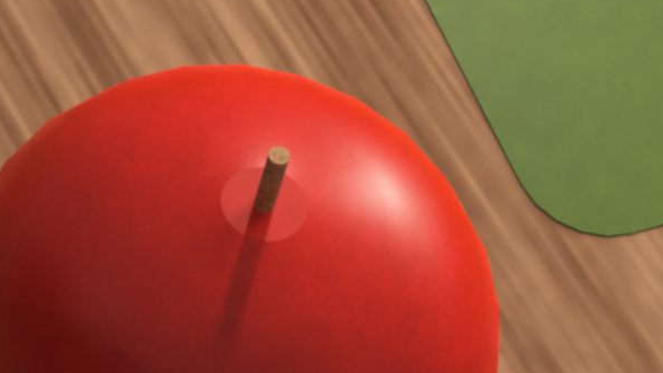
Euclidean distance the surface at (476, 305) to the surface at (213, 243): 3.6 cm
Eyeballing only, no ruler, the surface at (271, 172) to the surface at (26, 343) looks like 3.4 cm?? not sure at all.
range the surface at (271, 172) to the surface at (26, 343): 3.6 cm
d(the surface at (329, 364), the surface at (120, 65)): 10.8 cm
